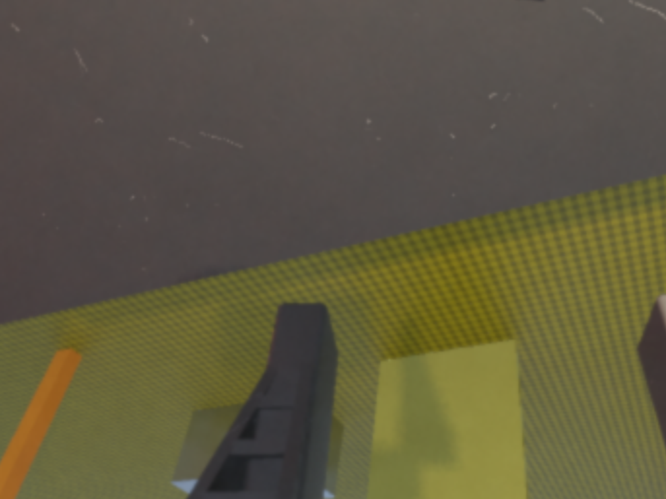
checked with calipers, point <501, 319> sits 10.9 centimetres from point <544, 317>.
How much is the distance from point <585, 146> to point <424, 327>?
141.1 centimetres
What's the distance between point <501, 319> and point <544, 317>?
10.9 centimetres
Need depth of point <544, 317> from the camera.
153.2 centimetres
